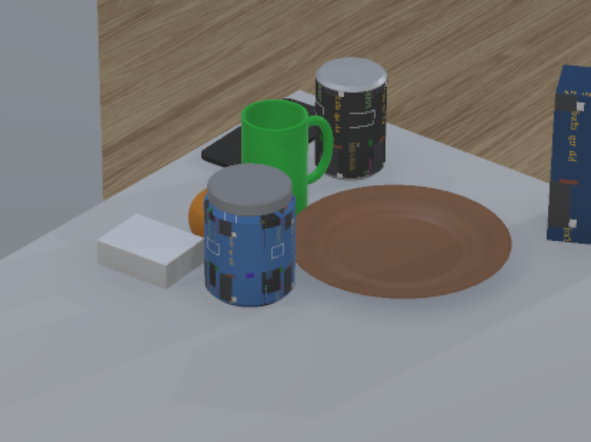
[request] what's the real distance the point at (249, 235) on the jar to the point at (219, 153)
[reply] 0.31 m
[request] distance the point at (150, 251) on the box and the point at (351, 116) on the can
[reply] 0.28 m
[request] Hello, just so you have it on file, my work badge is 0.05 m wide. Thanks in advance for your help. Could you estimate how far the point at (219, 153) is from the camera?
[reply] 3 m
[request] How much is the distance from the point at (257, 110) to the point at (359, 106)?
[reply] 0.11 m
